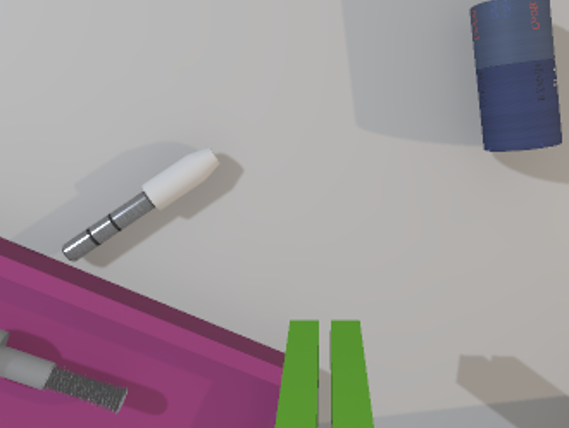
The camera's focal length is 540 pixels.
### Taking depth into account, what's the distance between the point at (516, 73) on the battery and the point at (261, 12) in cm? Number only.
8.6

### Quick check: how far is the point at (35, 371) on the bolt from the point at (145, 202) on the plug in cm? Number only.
5.7

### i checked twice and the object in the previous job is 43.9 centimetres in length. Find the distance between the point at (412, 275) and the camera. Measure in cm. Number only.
19.7

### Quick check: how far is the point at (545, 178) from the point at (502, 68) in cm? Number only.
5.5

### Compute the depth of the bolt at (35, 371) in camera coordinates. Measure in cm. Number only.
16.9

